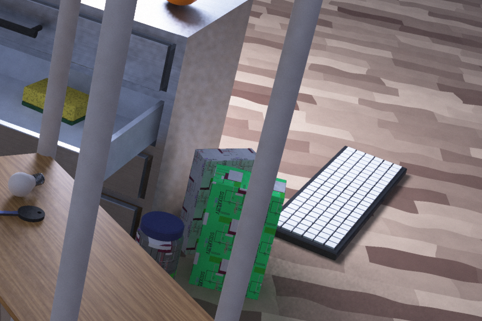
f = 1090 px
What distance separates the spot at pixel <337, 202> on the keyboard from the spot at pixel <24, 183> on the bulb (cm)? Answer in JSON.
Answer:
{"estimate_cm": 95}
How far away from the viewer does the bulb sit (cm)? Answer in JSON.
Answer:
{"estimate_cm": 103.6}
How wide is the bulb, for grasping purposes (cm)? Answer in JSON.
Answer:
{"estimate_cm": 2}
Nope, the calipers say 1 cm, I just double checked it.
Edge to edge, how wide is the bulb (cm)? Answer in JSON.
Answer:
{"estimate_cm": 1}
